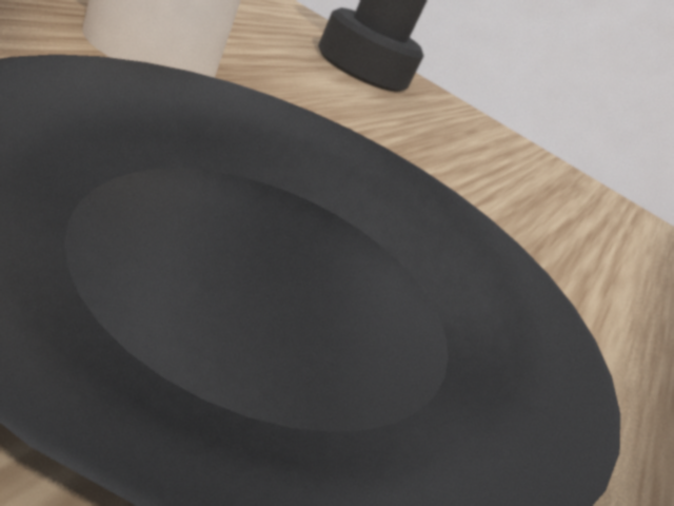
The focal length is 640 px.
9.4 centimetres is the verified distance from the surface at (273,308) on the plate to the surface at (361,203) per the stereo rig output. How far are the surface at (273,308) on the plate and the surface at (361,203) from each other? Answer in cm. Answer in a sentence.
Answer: Measured point to point, the surface at (273,308) on the plate and the surface at (361,203) are 9.4 centimetres apart.
